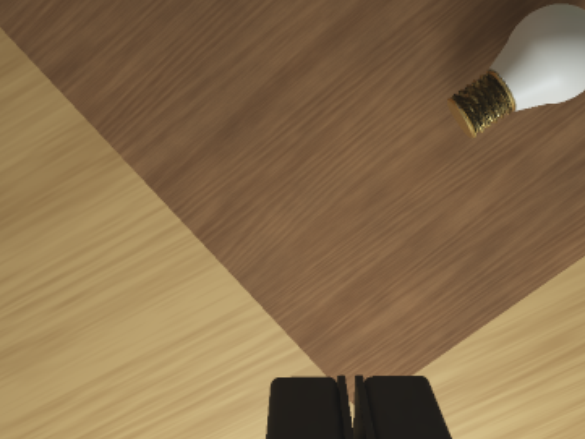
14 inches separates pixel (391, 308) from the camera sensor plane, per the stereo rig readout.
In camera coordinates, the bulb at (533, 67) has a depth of 11 inches.
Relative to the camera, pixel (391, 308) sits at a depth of 14 inches.
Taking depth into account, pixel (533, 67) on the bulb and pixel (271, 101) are 5 inches apart.
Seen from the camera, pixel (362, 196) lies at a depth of 13 inches.
